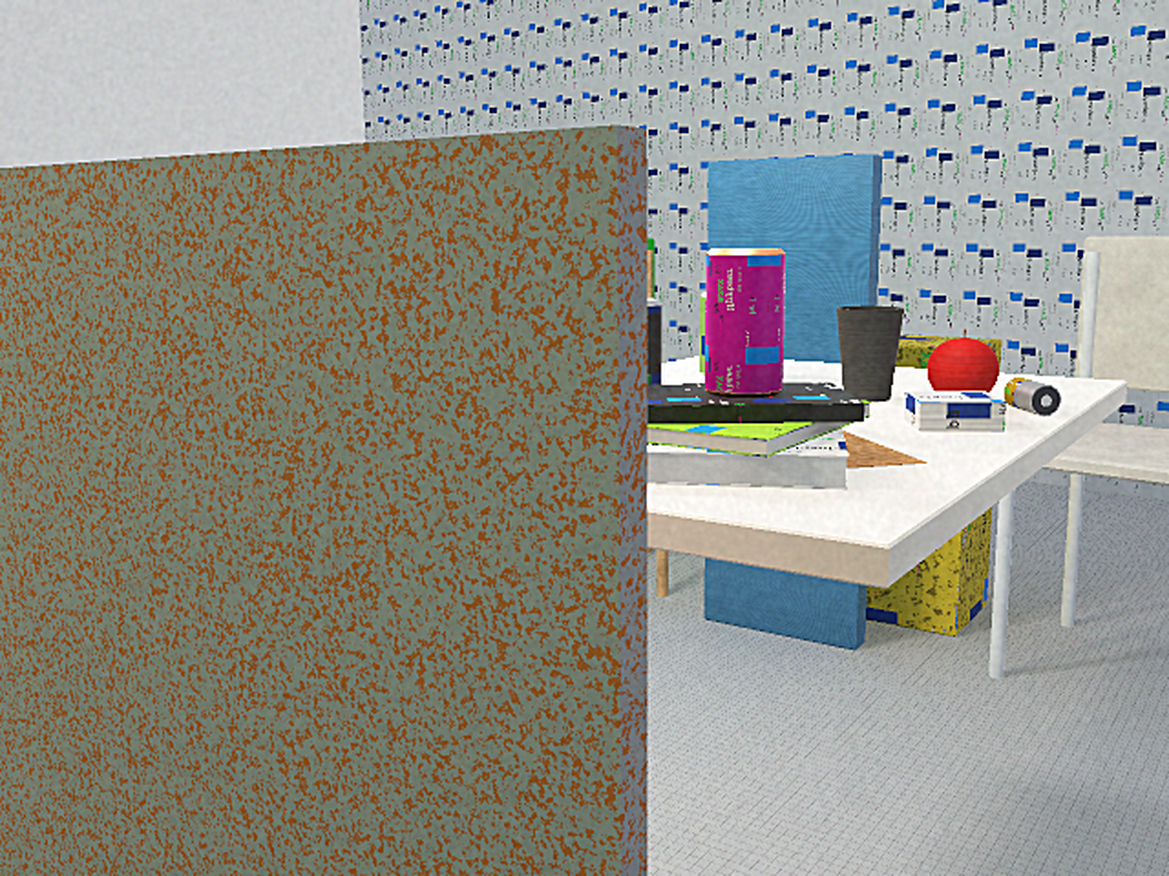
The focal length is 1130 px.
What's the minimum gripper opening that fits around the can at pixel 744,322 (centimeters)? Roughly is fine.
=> 6 centimeters
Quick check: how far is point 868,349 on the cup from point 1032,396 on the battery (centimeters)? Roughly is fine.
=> 18 centimeters
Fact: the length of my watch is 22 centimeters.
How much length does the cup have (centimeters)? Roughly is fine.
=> 10 centimeters
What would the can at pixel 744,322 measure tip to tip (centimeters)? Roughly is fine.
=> 12 centimeters
